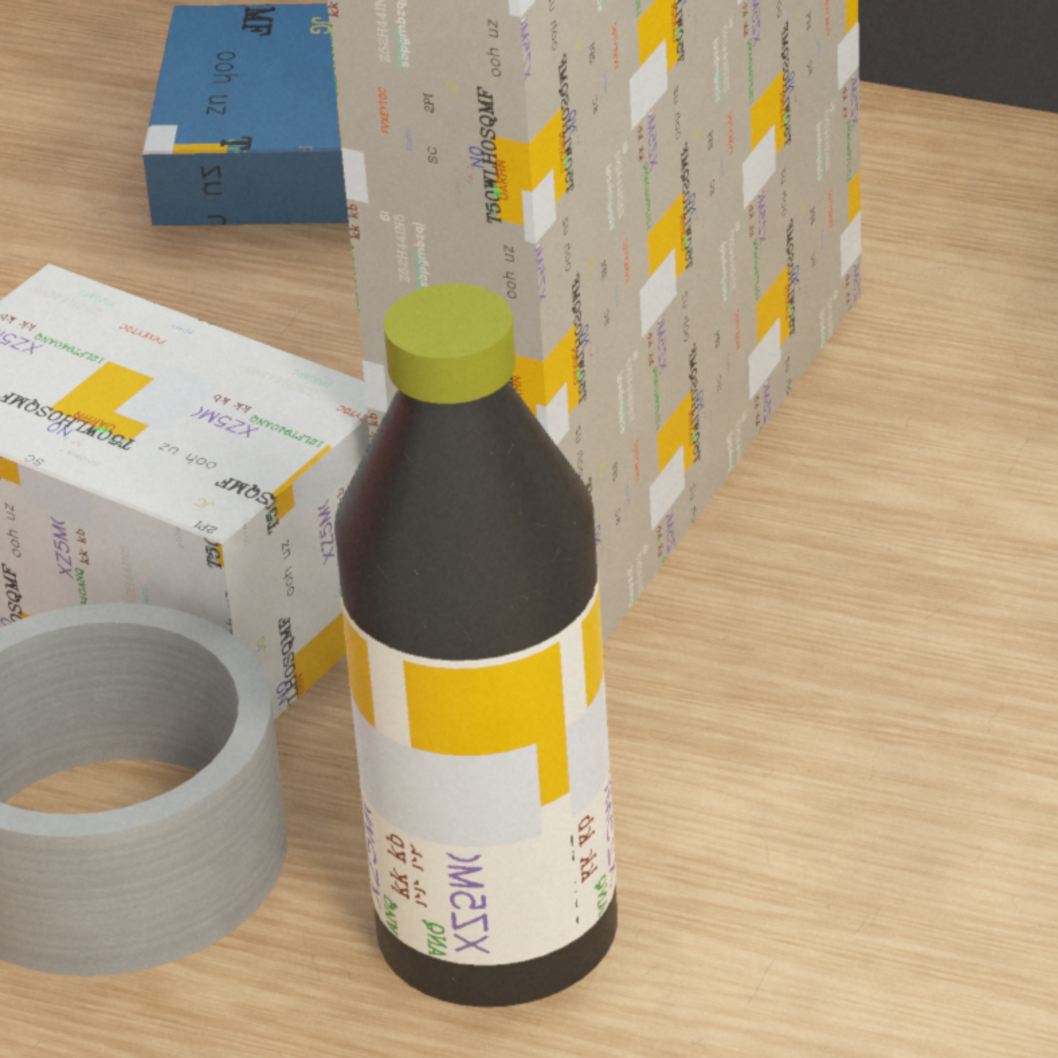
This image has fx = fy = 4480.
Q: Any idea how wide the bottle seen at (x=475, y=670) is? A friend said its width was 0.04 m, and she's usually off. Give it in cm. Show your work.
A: Depth ≈ 108.6 cm
Edge pixels: (346, 653), (601, 636)
Span in pixels = √((601 − 346)² + (653 − 636)²) = 256 px
Real span = depth × span in pixels ÷ focal length = 108.6 × 256 ÷ 4480 = 6.2 cm
